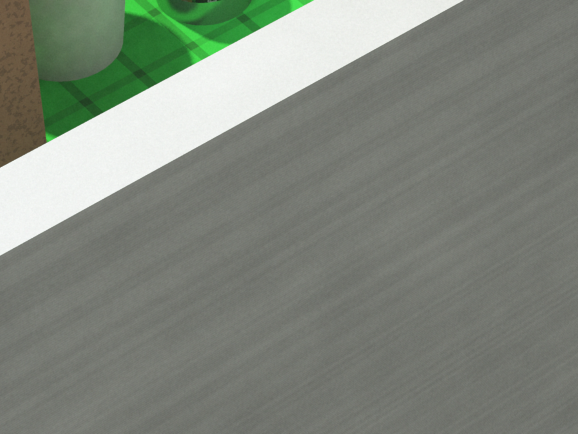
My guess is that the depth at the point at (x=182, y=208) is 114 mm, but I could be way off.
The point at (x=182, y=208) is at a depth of 518 mm.
